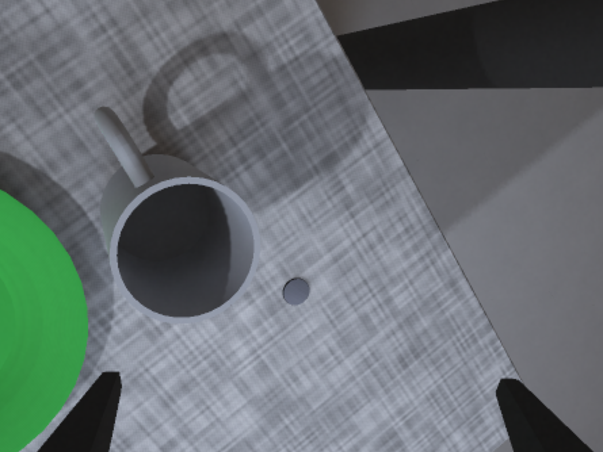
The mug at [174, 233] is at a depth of 33.6 cm.
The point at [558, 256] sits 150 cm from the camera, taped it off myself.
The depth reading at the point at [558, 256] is 150 cm.
